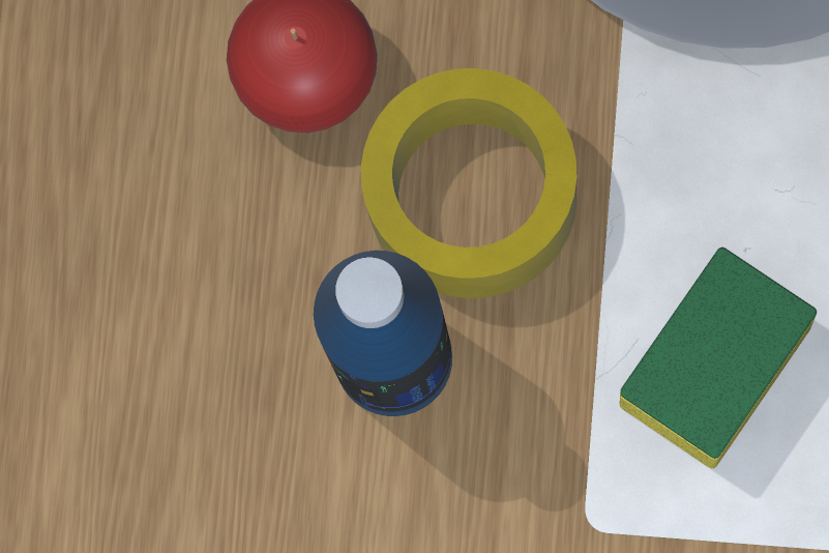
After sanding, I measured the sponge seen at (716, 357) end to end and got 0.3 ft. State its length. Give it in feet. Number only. 0.3
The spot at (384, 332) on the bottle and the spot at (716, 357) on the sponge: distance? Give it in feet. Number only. 0.6
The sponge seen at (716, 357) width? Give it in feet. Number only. 0.2
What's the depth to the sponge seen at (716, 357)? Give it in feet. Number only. 4.4
